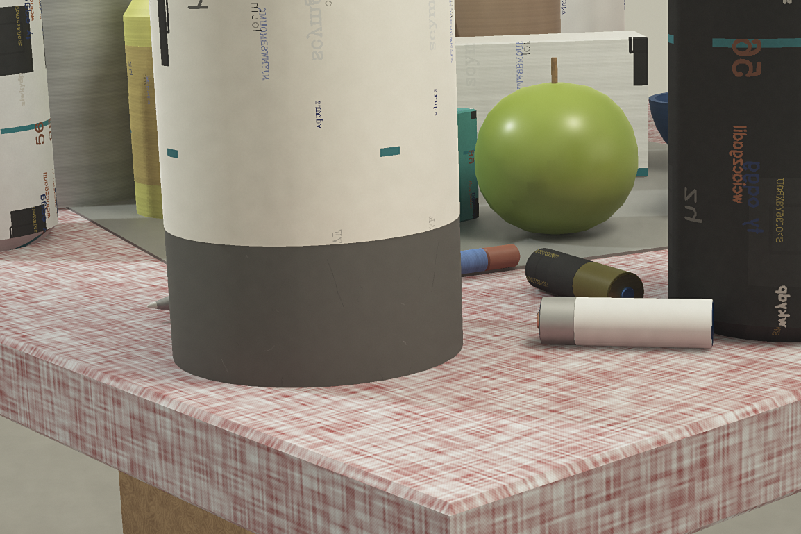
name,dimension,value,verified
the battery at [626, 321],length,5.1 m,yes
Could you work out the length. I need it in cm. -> It looks closer to 5.1 centimeters, so I'd double-check that 5.1 m.
